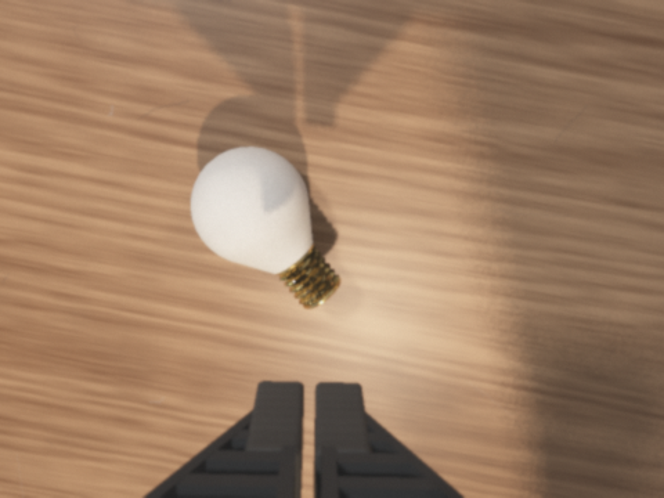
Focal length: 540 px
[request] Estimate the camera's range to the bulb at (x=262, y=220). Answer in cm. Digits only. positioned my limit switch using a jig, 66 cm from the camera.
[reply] 15.9
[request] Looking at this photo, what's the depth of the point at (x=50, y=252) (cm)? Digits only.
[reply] 20.4
